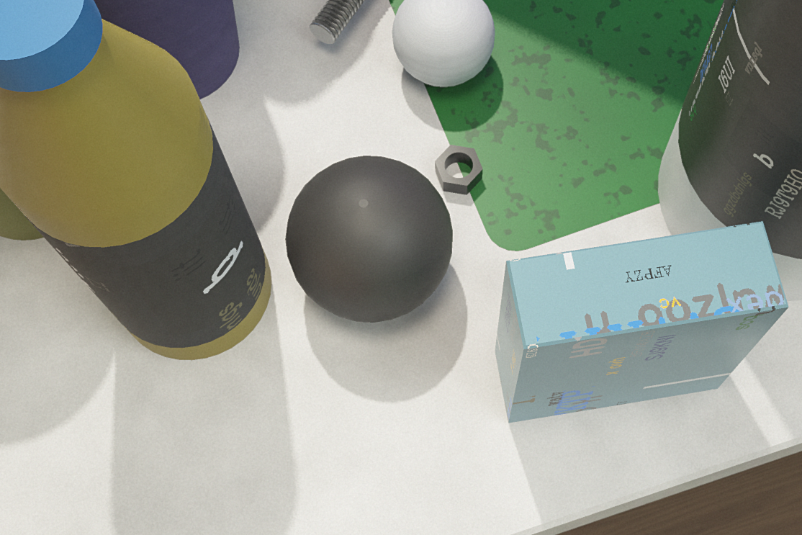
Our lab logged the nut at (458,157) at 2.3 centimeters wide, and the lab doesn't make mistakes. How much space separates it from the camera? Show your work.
Real span = 2.3 cm (from the question)
Endpoints: (435, 166), (482, 173)
Span in the image = √((482 − 435)² + (173 − 166)²) = 48 px
Focal length ≈ 1060 px
Depth = focal length × real span / span in the image = 1060 × 2.3 / 48 = 50.8 cm
